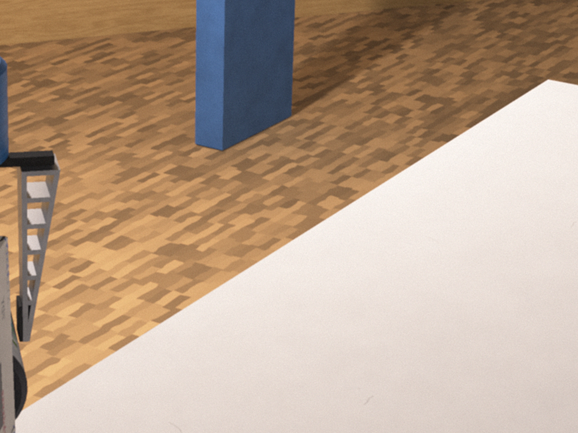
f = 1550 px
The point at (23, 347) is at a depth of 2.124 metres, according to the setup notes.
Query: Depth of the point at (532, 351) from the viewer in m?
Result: 0.985 metres from the camera.
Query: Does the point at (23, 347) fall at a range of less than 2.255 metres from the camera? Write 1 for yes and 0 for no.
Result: 1
